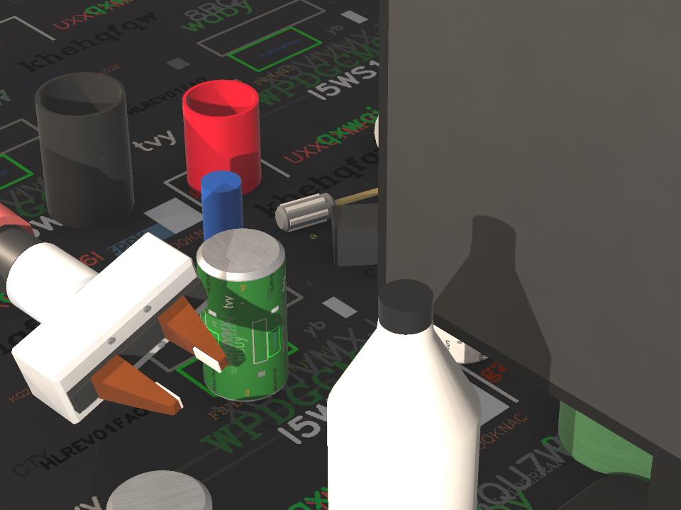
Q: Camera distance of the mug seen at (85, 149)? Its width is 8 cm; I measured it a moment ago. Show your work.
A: Actual size ≈ 8.0 cm (as stated)
Edges: (41, 154), (129, 146)
Size in the image = √((129 − 41)² + (154 − 146)²) = 88 px
Focal length ≈ 1860 px
Depth = focal length × actual size / size in the image = 1860 × 8.0 / 88 = 169.1 cm
